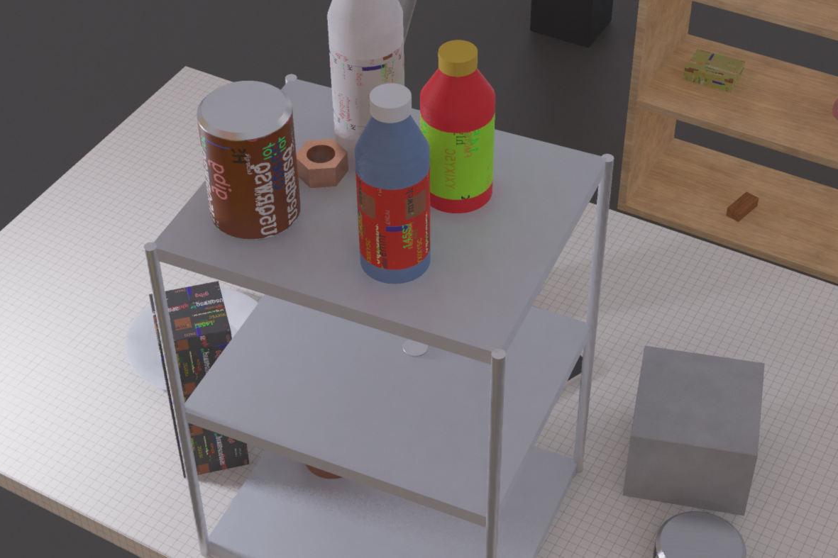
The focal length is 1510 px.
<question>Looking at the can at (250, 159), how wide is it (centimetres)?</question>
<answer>7.3 centimeters</answer>
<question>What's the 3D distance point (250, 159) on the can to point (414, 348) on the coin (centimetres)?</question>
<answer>31.6 centimeters</answer>
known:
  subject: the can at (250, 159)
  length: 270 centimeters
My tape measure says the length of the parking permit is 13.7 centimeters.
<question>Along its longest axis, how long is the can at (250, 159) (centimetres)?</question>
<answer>About 12.6 centimeters, going by the photo. Is 270 centimeters a typo?</answer>
